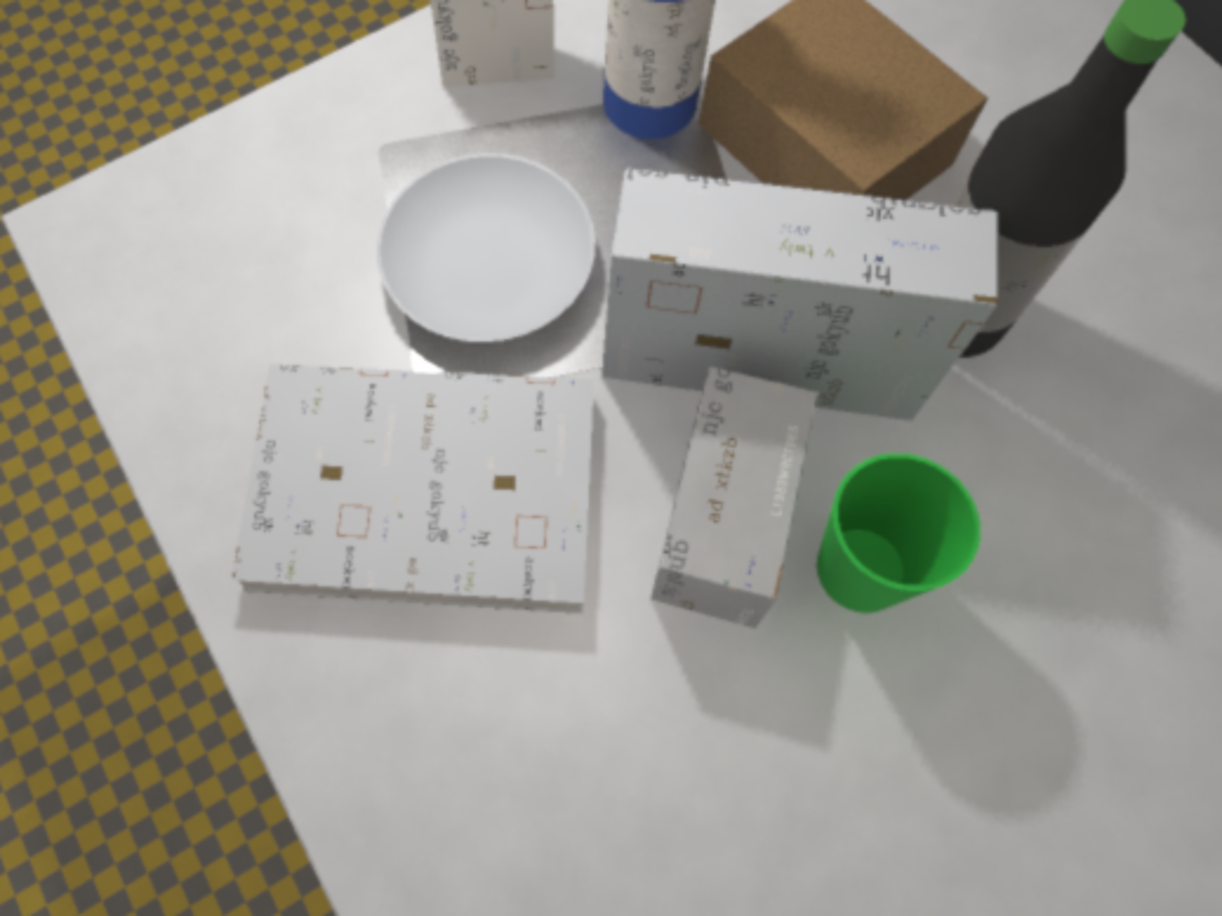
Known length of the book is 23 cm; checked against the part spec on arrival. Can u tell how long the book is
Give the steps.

Physical size ≈ 23.0 cm (as stated)
Answer: 23.0 cm
